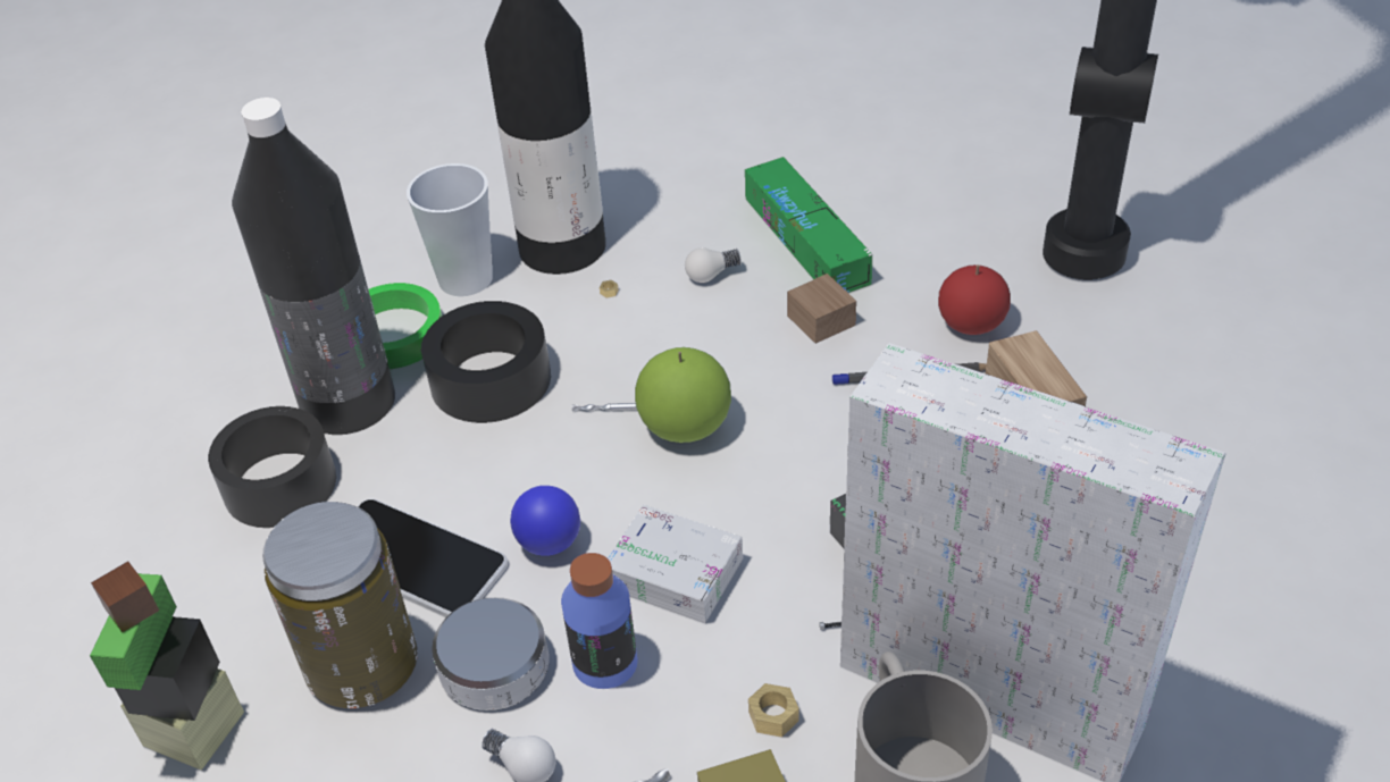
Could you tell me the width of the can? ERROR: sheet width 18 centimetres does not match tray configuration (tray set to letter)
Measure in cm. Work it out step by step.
Depth ≈ 109.7 cm
Endpoints: (435, 664), (546, 642)
Size in the image = sqrt((546 - 435)^2 + (664 - 642)^2) = 113 px
Focal length ≈ 1490 px
Physical size = depth * size in the image / focal length = 109.7 * 113 / 1490 = 8.3 cm
